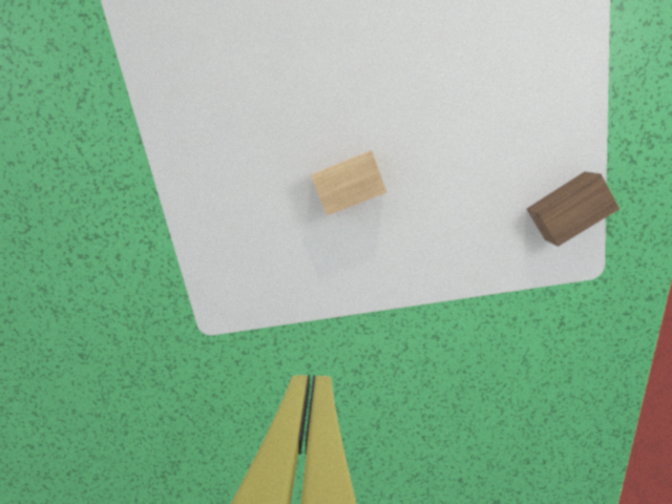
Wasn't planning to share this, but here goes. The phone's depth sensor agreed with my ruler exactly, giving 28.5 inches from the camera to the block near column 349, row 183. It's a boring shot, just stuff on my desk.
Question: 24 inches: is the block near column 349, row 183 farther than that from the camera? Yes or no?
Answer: Yes

